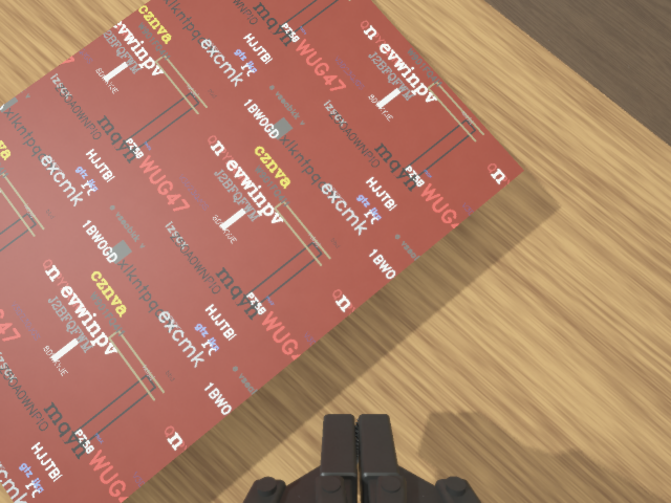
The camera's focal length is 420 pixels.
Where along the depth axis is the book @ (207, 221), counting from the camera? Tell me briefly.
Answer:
The distance from the camera to the book @ (207, 221) is 5.9 in.
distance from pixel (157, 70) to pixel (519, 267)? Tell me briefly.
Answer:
The segment joining pixel (157, 70) and pixel (519, 267) has a length of 6.5 in.
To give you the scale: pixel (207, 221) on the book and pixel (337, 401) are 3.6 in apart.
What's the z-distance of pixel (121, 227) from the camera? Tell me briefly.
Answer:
Seen from the camera, pixel (121, 227) lies at a depth of 6 in.
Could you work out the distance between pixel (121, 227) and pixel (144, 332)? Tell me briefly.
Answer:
The direct distance between pixel (121, 227) and pixel (144, 332) works out to 1.5 in.
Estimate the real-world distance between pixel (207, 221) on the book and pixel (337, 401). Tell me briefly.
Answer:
The Euclidean distance from pixel (207, 221) on the book to pixel (337, 401) measures 3.6 in.
